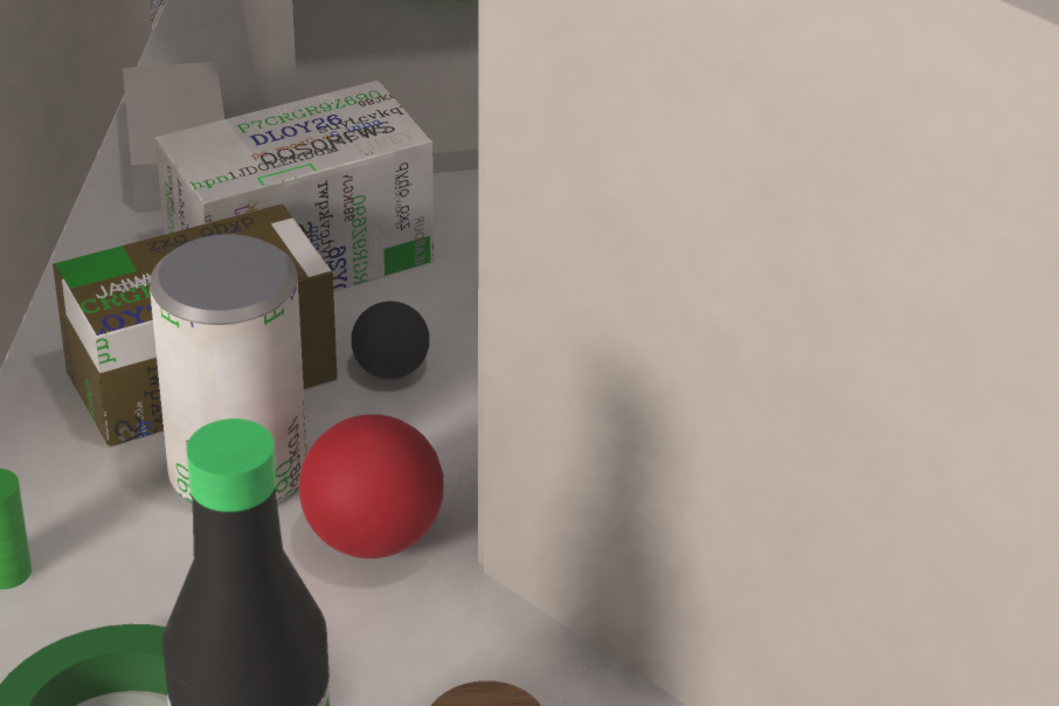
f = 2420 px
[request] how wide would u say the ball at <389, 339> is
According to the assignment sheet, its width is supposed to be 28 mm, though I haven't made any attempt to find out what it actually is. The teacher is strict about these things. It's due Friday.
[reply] about 39 mm
